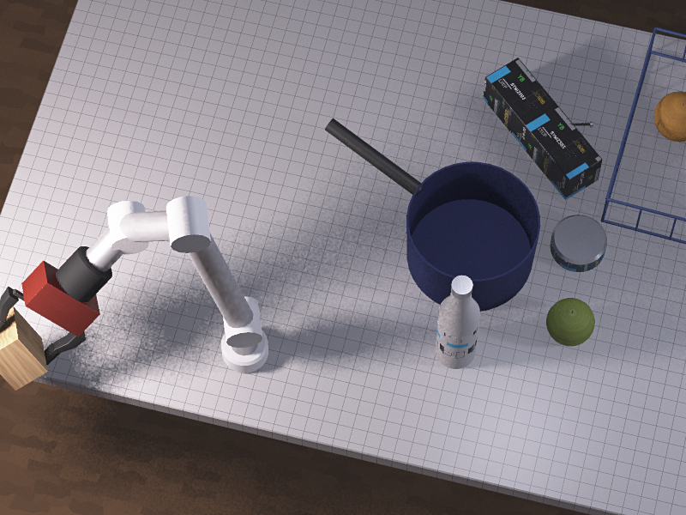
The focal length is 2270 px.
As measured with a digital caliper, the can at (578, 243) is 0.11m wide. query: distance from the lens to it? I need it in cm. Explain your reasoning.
Real size = 11.0 cm (from the question)
Endpoints: (550, 243), (606, 243)
Size in pixels = 606 − 550 = 56 px
Depth = focal length × real size / size in pixels = 2270 × 11.0 / 56 = 445.9 cm
